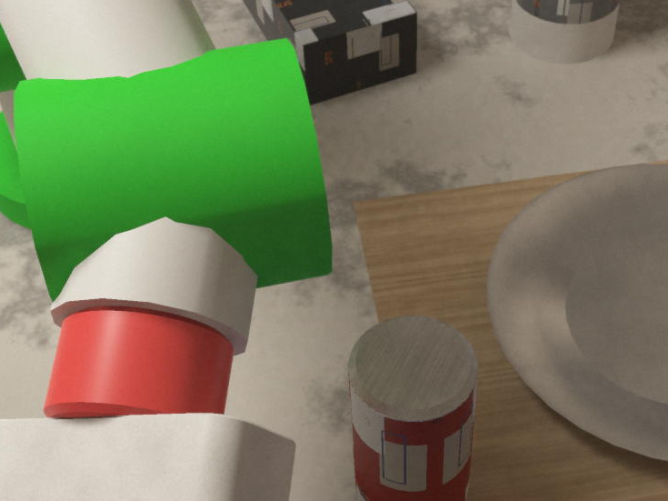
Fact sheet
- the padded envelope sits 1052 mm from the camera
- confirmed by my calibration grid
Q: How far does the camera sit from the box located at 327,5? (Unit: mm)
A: 867
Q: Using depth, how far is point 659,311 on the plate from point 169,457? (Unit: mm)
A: 423
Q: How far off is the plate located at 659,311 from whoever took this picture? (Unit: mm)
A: 718
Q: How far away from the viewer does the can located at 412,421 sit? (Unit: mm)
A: 537
